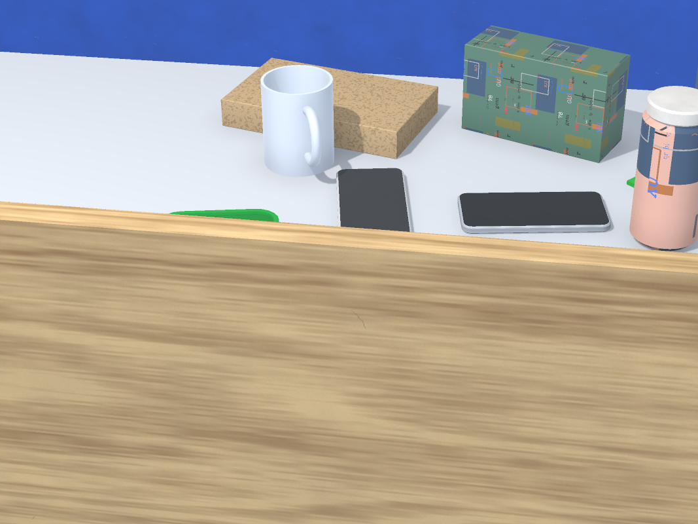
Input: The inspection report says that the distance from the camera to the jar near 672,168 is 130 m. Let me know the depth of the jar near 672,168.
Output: It looks closer to 125.4 cm, so I'd double-check that 130 m.
